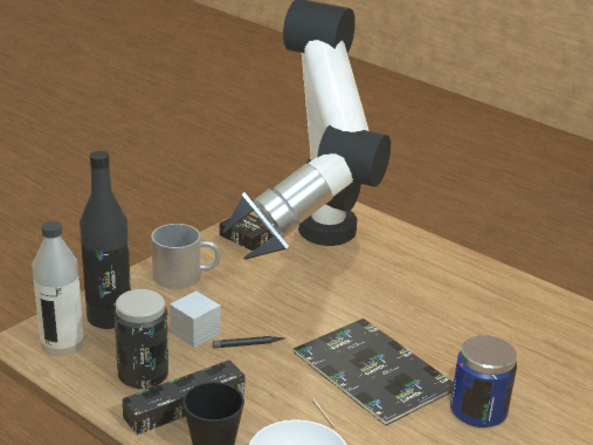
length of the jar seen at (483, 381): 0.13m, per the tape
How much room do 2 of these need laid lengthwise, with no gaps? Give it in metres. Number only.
0.26
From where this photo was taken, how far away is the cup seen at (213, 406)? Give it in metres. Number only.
1.49
